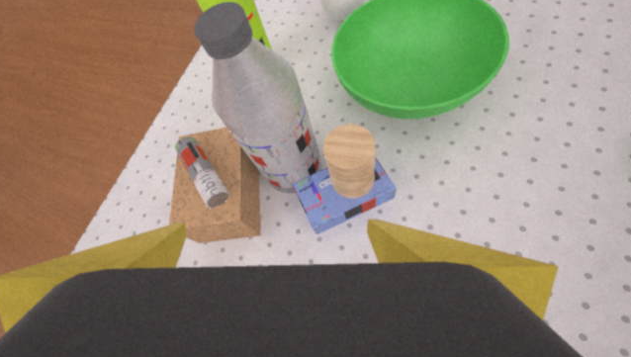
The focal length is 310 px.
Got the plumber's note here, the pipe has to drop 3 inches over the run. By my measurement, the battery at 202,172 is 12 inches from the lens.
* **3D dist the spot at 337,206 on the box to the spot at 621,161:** 11 inches.
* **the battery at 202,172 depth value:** 12 inches.
